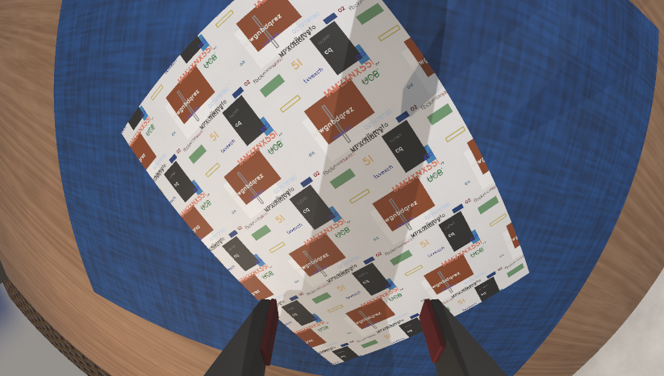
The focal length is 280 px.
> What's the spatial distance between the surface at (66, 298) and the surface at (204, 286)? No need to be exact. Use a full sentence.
A string stretched from the surface at (66, 298) to the surface at (204, 286) would measure 38 cm.
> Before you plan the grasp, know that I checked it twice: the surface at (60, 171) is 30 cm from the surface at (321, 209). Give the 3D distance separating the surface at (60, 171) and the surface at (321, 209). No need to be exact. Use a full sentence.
The surface at (60, 171) and the surface at (321, 209) are 30 cm apart.
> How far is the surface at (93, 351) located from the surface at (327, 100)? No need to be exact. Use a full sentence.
The distance from the surface at (93, 351) to the surface at (327, 100) is 69 cm.
